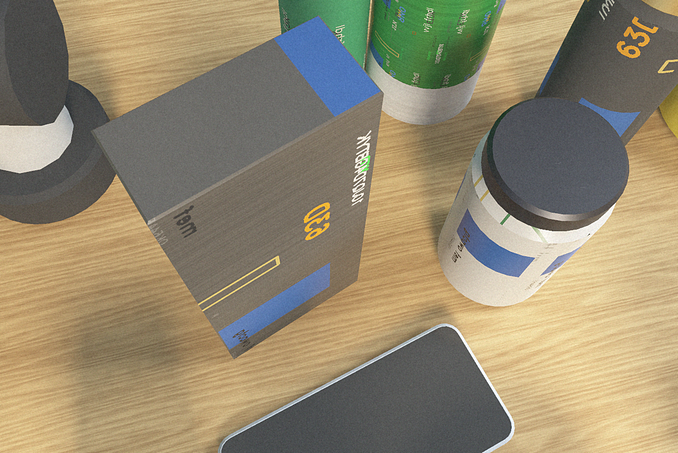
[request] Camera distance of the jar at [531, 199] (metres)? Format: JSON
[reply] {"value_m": 0.263}
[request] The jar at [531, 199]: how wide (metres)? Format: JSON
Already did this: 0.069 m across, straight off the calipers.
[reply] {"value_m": 0.069}
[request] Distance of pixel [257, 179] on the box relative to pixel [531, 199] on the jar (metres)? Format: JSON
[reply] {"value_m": 0.135}
